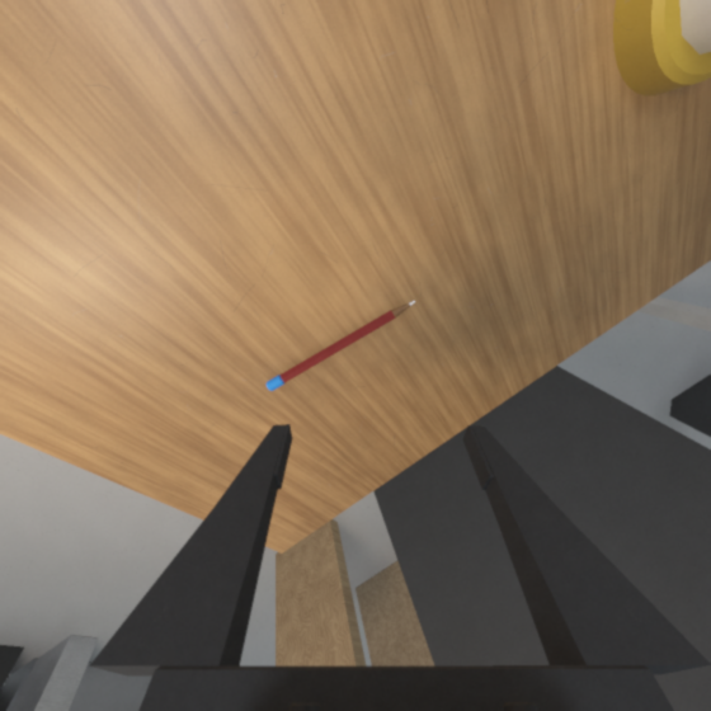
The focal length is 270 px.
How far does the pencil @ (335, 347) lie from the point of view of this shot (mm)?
177 mm
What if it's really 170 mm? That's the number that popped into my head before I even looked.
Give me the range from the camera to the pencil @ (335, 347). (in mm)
177 mm
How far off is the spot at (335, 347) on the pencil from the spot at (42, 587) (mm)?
2007 mm
